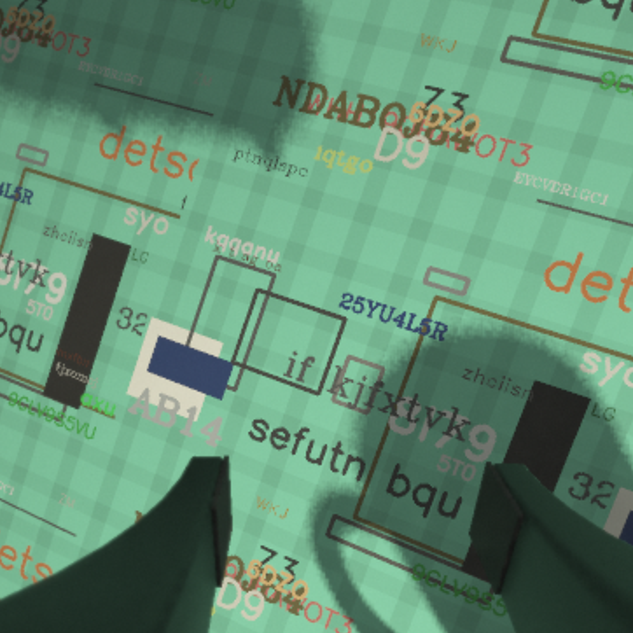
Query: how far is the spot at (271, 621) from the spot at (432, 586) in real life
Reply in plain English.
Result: The vector from the spot at (432, 586) to the spot at (271, 621) has a length of 0.07 metres.
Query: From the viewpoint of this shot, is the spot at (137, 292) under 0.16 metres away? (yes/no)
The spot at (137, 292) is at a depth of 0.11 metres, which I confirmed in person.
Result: Yes
